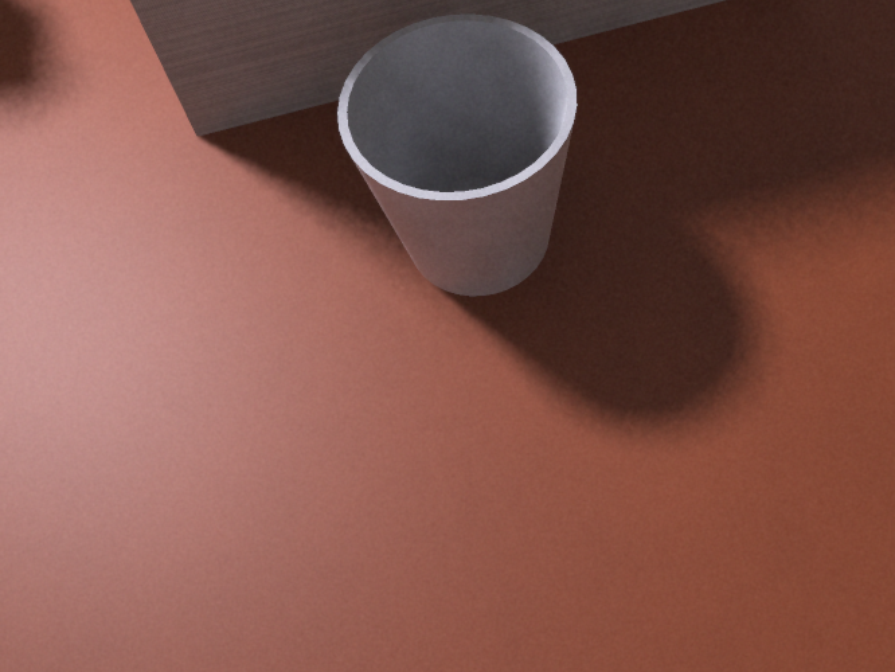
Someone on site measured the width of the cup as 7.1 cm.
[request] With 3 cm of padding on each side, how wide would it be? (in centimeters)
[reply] 13.1 cm
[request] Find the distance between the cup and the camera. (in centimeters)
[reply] 39.7 cm
